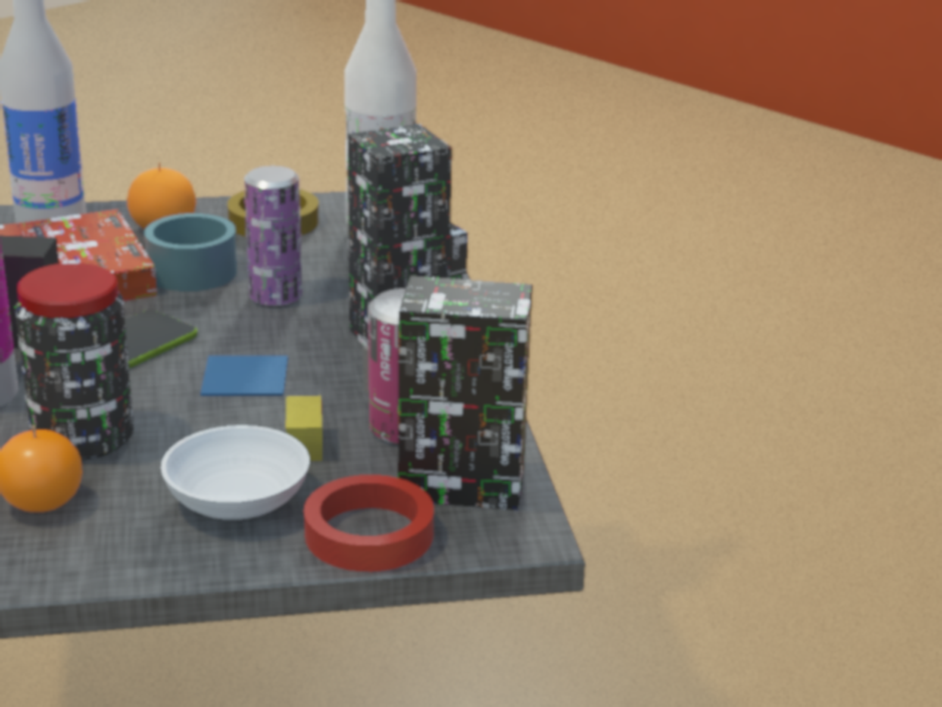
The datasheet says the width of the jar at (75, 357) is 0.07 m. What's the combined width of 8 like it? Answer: 0.56 m
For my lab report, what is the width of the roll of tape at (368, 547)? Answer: 0.08 m
